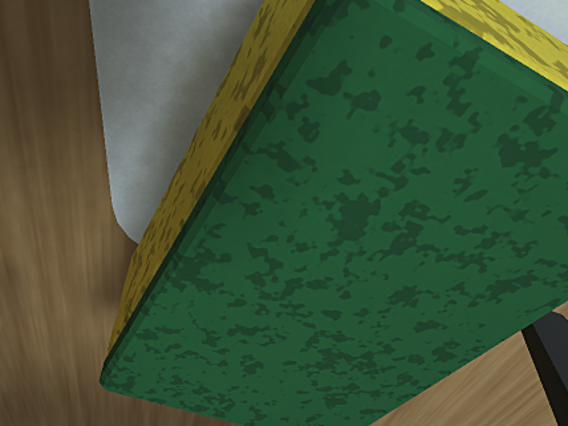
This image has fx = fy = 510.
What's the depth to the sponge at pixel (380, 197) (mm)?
65
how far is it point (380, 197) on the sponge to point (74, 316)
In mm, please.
112
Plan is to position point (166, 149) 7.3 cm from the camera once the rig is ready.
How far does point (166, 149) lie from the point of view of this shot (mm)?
102
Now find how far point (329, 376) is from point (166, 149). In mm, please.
55
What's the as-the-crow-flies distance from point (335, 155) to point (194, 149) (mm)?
38
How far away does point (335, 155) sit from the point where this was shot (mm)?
60
